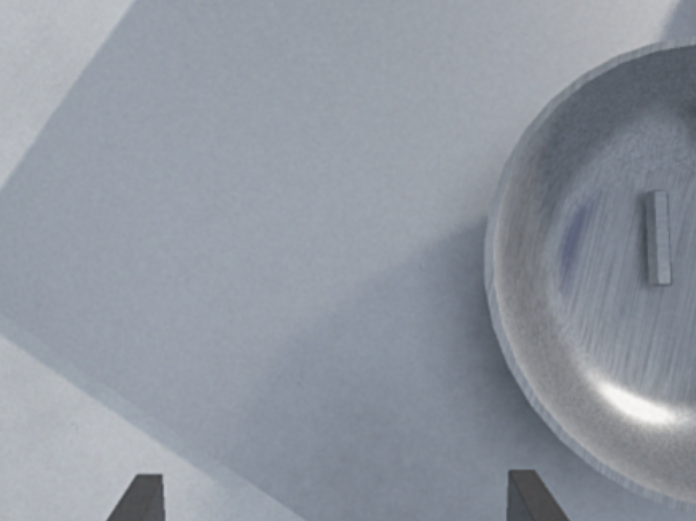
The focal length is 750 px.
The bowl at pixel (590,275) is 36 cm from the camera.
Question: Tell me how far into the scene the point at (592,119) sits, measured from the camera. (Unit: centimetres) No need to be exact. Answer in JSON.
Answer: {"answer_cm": 35}

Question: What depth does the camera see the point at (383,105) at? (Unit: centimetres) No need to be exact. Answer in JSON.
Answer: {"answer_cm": 38}

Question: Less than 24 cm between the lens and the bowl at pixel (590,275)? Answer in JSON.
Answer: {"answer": false}

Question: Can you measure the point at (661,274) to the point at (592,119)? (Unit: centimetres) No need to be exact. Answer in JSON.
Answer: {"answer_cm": 8}

